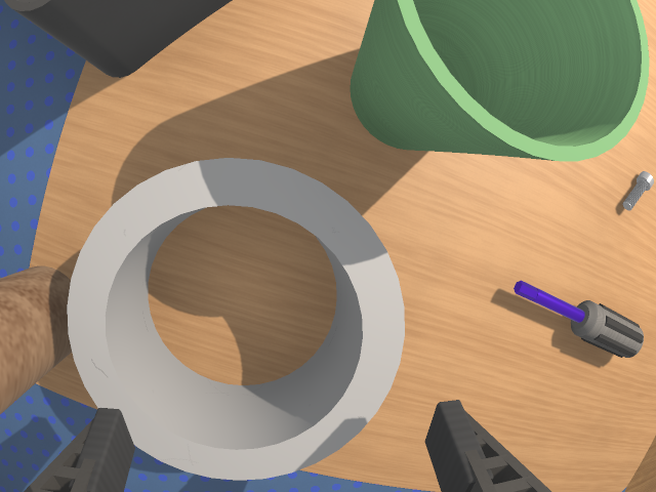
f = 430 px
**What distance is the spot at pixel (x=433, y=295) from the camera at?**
0.175 m.

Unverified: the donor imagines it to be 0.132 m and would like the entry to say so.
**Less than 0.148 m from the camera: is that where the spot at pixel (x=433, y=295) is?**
No.

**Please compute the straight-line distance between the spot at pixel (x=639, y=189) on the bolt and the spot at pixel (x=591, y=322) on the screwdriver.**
0.074 m.

